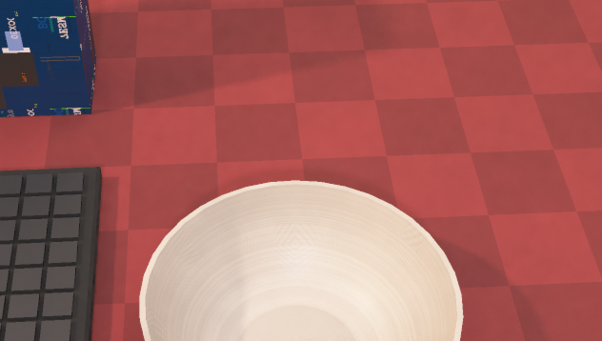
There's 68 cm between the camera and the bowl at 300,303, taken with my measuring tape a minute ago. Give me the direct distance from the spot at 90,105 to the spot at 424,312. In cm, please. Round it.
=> about 34 cm
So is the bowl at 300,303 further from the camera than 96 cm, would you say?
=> no
